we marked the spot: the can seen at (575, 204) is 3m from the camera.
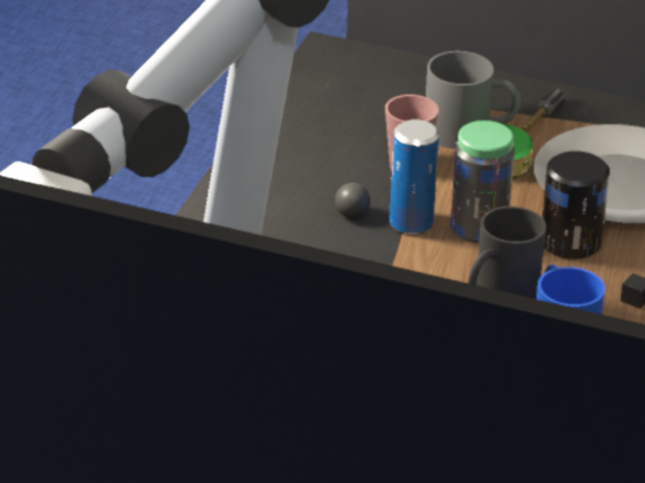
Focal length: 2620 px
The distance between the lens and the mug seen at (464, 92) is 3.2m.
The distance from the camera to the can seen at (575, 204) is 3m.
